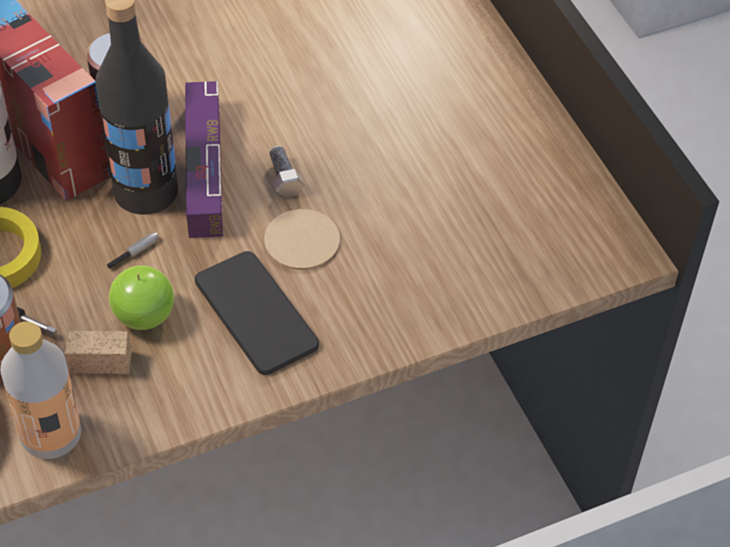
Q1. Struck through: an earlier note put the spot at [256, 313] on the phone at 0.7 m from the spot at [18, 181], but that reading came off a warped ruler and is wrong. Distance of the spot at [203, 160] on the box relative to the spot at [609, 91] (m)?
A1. 0.5

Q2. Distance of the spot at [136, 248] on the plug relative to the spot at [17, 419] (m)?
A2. 0.3

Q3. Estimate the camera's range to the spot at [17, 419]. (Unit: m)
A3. 1.6

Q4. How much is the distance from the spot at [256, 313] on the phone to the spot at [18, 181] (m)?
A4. 0.3

